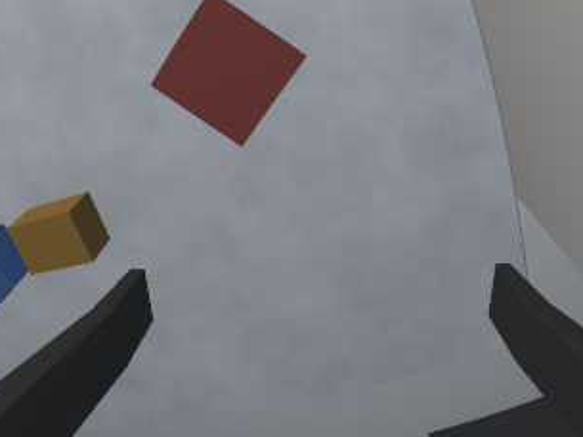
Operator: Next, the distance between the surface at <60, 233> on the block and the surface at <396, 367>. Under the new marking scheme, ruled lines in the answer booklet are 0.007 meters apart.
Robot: approx. 0.307 meters
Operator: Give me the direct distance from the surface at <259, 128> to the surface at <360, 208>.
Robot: approx. 0.094 meters
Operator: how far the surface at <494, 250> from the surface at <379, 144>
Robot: approx. 0.132 meters
